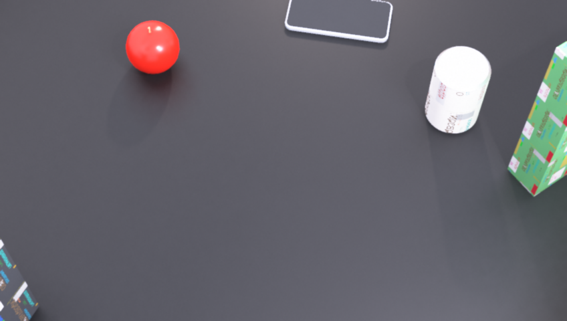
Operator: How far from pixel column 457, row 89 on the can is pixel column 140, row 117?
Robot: As the crow flies, pixel column 457, row 89 on the can to pixel column 140, row 117 is 44.4 centimeters.
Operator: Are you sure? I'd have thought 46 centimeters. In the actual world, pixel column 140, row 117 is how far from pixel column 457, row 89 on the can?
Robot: The distance from pixel column 457, row 89 on the can to pixel column 140, row 117 is 44.4 centimeters.
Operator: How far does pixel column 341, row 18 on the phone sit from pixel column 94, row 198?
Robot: From pixel column 341, row 18 on the phone to pixel column 94, row 198 it is 45.5 centimeters.
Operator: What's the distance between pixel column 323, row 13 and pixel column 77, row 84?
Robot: The 3D distance between pixel column 323, row 13 and pixel column 77, row 84 comes to 37.8 centimeters.
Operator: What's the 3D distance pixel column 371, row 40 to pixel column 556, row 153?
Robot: Measured point to point, pixel column 371, row 40 and pixel column 556, row 153 are 34.9 centimeters apart.
